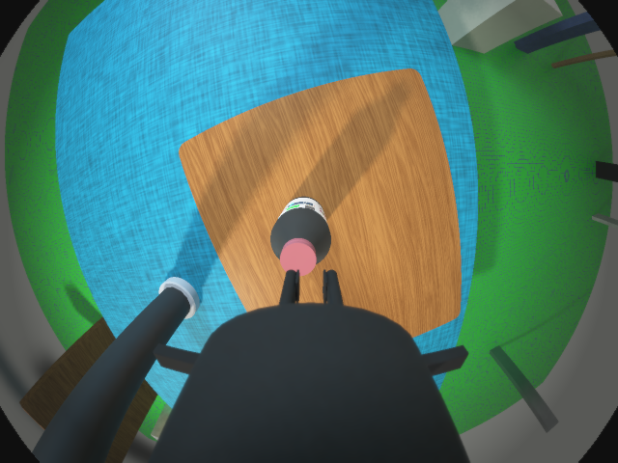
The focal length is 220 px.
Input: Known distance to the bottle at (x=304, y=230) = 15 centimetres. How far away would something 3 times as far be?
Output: 45 centimetres
